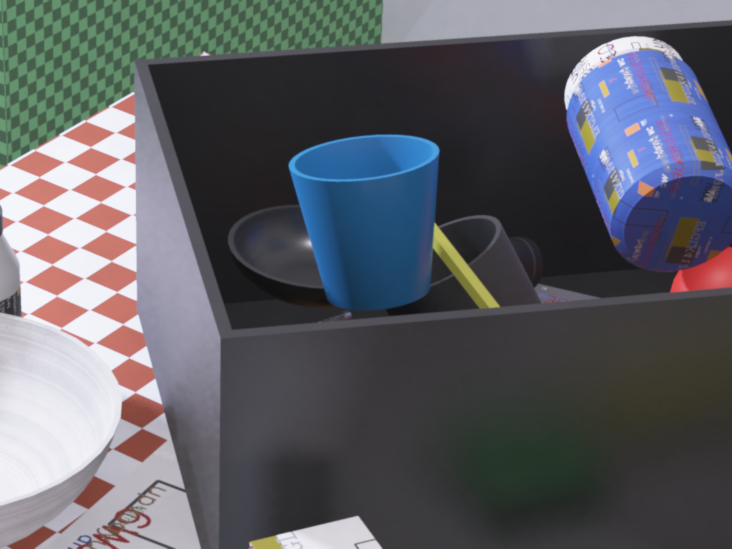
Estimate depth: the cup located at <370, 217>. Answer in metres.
1.45
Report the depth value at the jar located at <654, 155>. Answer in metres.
1.56
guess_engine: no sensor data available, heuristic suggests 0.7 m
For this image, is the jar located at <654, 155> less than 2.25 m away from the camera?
yep
